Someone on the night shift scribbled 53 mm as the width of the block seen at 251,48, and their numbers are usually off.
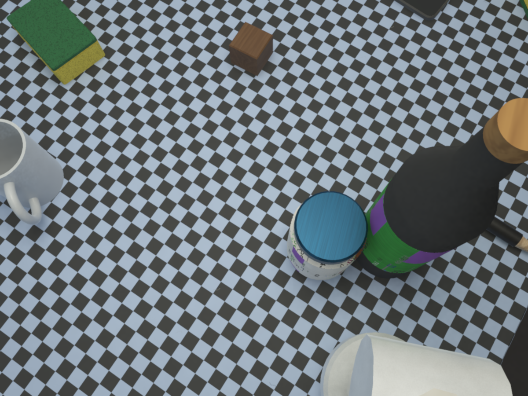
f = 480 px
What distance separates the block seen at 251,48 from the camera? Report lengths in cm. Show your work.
Actual size ≈ 5.1 cm
Edges: (233, 39), (269, 57)
Size in pixels = √((269 − 233)² + (57 − 39)²) = 40 px
Distance = focal length × actual size / size in pixels = 480 × 5.1 / 40 = 61.2 cm
